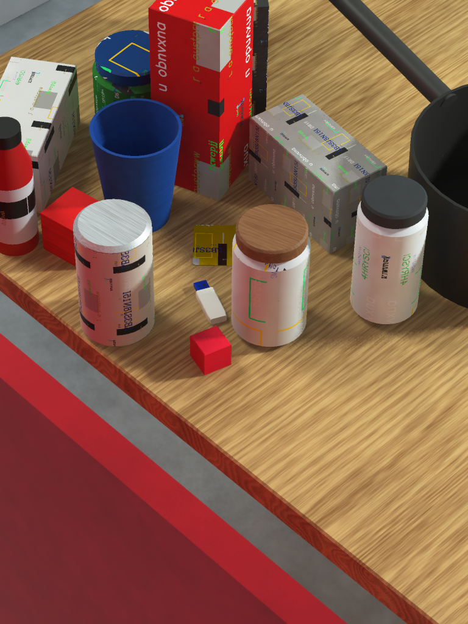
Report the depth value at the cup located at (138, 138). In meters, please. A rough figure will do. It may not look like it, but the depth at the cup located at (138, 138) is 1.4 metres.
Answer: 1.4 metres
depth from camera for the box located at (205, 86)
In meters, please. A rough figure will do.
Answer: 1.4 metres
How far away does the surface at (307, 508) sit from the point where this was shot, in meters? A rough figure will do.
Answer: 1.2 metres
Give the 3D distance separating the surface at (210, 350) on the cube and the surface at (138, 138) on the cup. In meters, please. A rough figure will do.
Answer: 0.2 metres
